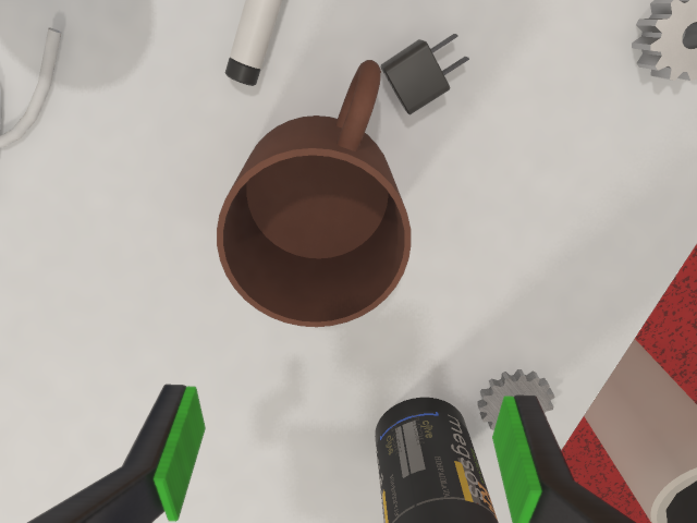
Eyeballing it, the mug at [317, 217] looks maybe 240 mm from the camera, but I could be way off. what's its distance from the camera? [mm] 309 mm
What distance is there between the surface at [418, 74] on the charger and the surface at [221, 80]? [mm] 105 mm
